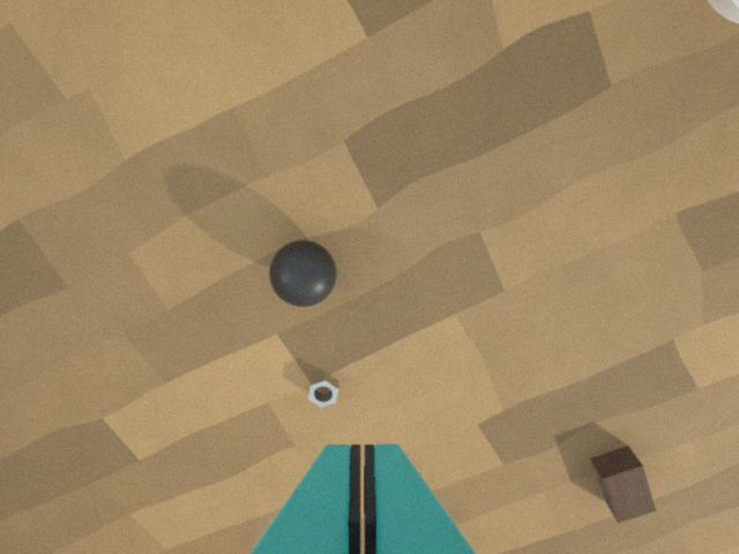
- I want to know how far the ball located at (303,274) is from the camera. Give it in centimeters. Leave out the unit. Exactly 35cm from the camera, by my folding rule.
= 35
